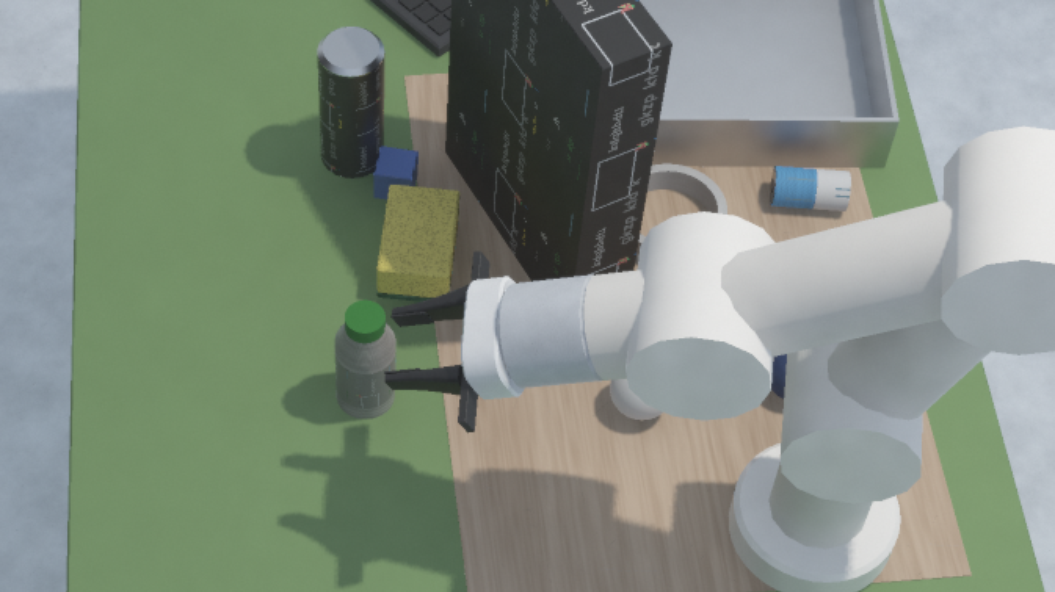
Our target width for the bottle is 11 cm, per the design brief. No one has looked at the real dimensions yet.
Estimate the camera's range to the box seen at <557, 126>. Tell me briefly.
The box seen at <557, 126> has a depth from the camera of 150 cm.
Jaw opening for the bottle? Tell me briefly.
For the bottle, the width is 4 cm.
